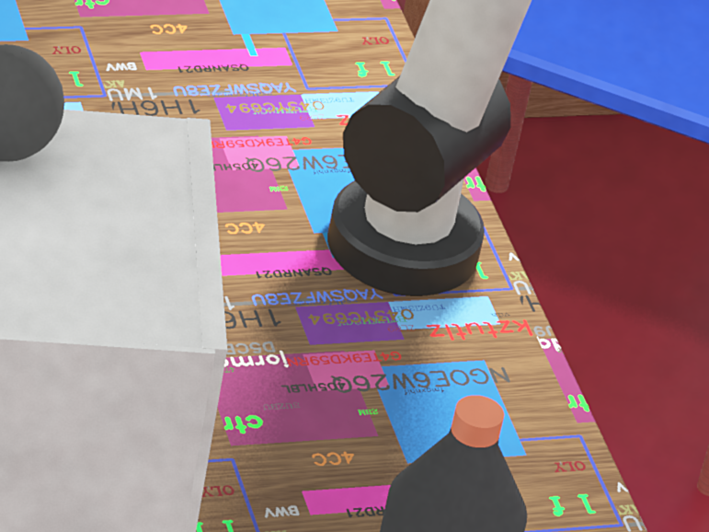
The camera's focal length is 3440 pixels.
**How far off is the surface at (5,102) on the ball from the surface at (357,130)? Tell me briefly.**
About 0.72 m, straight-line.

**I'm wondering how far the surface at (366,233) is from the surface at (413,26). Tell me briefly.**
It's about 1.5 m.

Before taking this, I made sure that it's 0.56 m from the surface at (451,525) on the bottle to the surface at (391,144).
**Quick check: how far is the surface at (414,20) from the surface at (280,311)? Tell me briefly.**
It comes to 1.55 m.

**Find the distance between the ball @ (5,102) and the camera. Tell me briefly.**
It's 1.92 m away.

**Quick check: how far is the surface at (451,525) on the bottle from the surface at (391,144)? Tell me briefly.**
It comes to 0.56 m.

